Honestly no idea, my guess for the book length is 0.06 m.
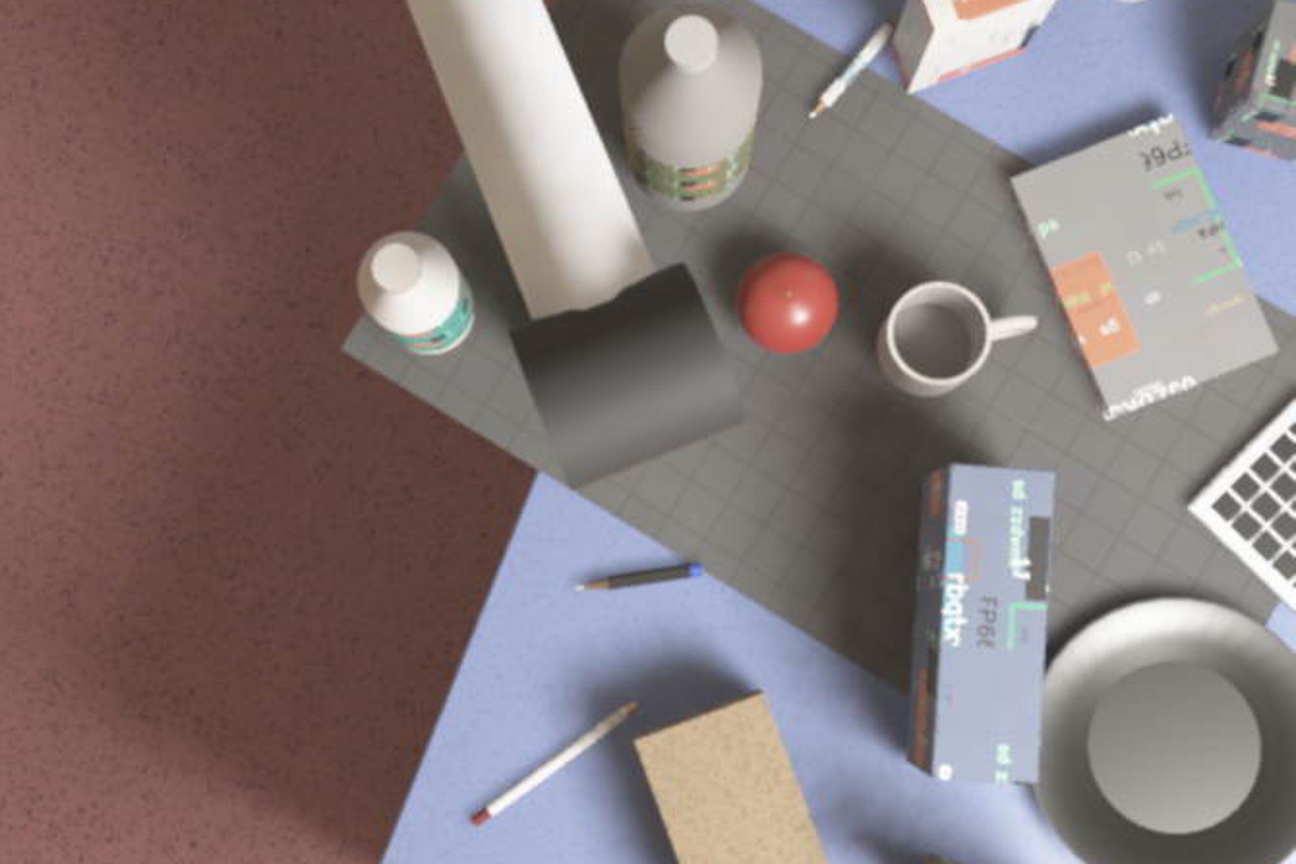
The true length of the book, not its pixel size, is 0.18 m.
